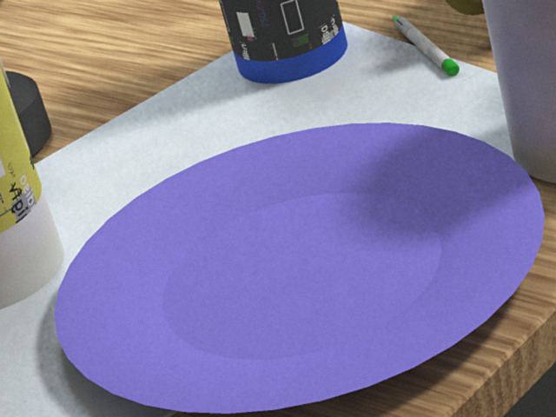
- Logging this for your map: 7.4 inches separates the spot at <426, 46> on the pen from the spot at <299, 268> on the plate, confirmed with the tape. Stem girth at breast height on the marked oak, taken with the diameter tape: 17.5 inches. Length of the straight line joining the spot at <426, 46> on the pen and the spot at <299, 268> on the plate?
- Taking depth into account, the spot at <426, 46> on the pen and the spot at <299, 268> on the plate are 7.4 inches apart.
